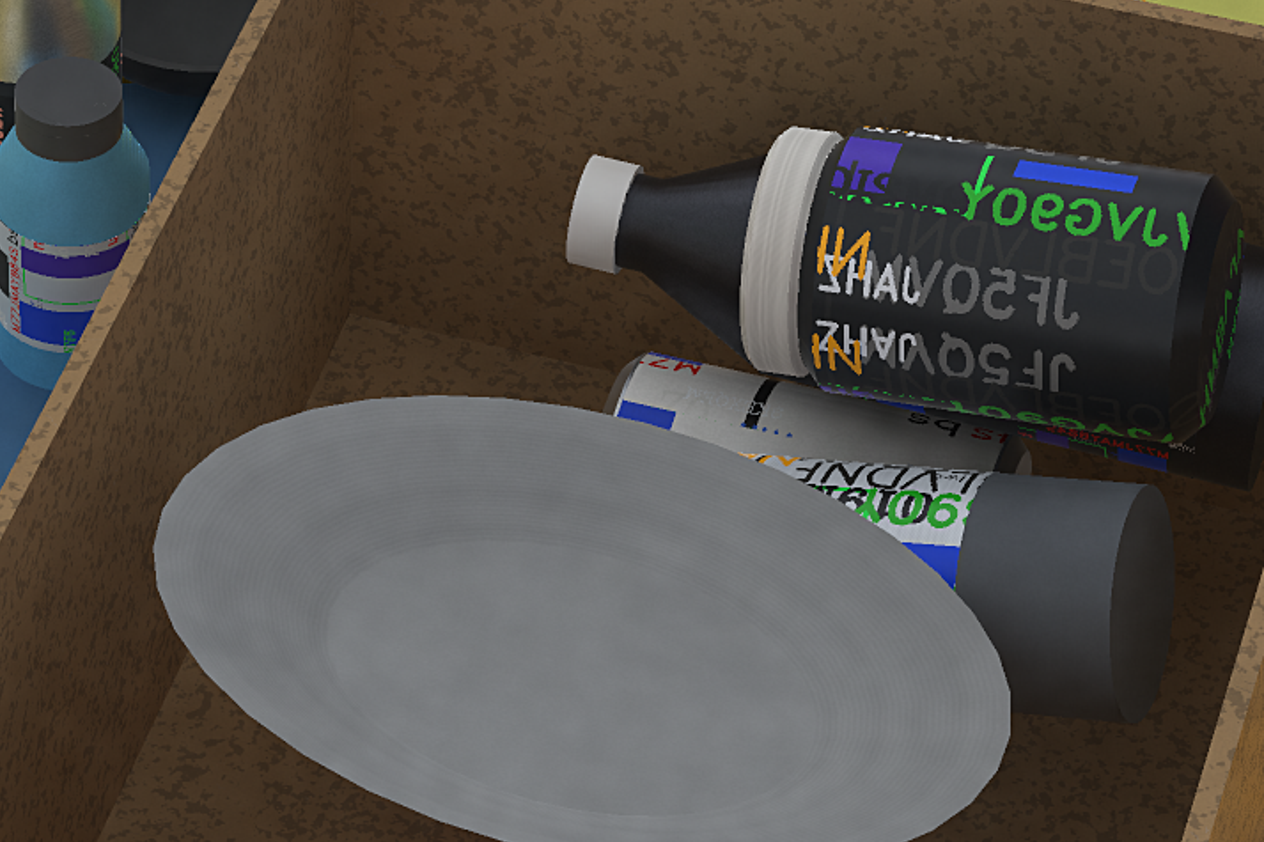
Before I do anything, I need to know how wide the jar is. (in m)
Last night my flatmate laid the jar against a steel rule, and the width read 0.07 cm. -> About 0.07 m, going by the photo. Is 0.07 cm a typo?
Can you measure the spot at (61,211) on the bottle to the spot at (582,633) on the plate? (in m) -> 0.27 m
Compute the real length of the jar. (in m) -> 0.13 m
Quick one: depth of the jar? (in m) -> 1.61 m
